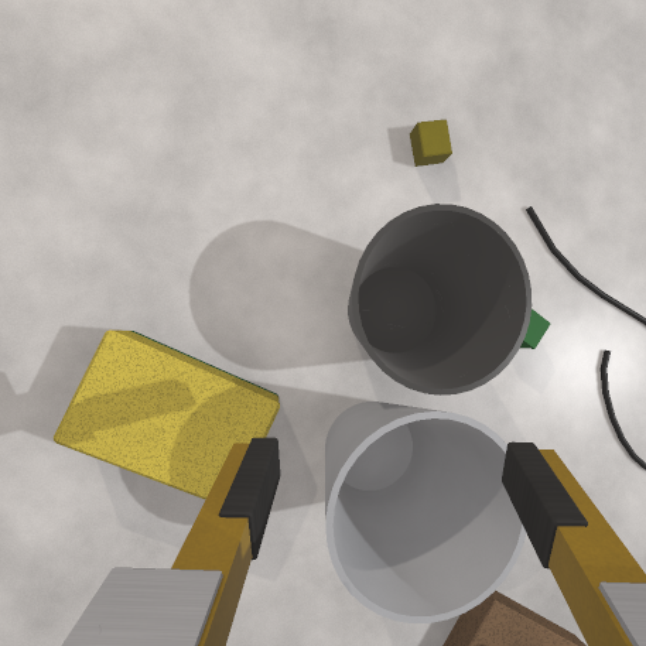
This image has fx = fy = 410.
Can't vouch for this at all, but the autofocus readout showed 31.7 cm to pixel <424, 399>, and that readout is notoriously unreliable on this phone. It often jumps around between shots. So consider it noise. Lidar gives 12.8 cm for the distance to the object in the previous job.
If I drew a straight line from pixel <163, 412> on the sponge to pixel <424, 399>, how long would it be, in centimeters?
around 16.5 cm
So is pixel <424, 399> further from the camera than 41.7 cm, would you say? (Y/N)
N
